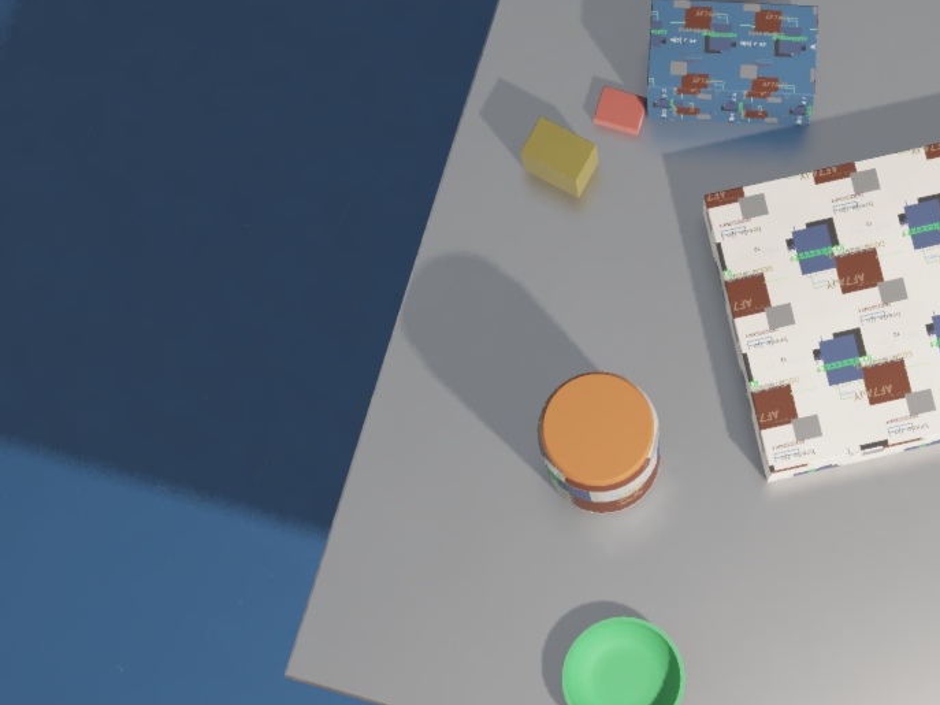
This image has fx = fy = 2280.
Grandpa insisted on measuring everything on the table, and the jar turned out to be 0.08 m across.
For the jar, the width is 0.08 m.
